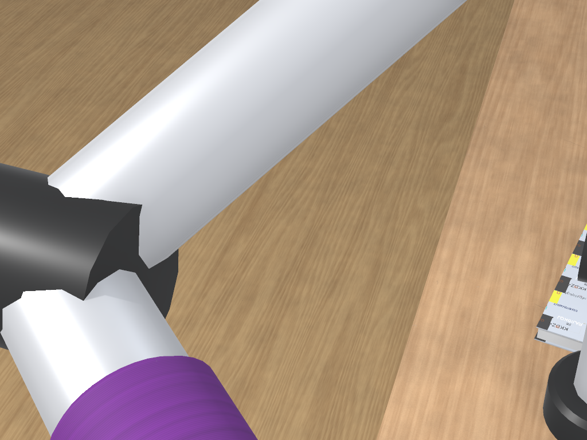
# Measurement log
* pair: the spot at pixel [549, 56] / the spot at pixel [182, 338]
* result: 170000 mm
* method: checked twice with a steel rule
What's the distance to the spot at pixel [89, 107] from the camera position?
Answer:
about 2641 mm
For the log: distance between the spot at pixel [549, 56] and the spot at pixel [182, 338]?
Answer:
170000 mm can't be right. It looks like about 1044 mm.
